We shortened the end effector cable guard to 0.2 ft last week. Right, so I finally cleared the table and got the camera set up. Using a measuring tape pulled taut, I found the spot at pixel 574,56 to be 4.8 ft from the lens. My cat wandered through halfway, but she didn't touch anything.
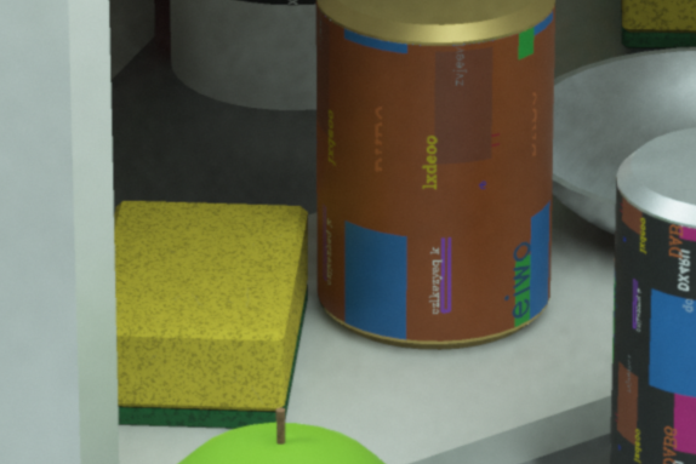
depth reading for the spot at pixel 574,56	4.8 ft
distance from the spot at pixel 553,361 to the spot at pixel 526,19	0.3 ft
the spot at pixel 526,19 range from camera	4.1 ft
